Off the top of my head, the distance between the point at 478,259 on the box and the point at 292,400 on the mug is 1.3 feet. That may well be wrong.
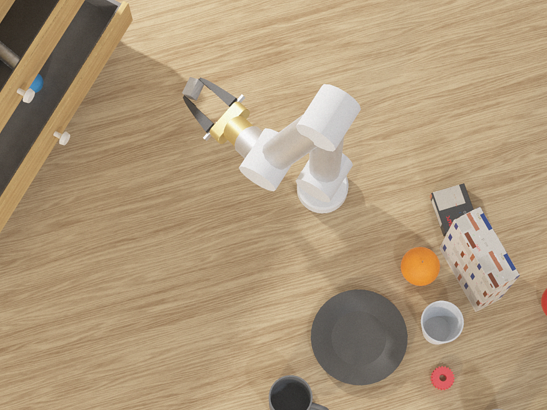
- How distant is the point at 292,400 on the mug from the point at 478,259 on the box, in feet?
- 1.5 feet
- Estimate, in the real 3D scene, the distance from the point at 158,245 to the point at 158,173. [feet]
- 0.5 feet
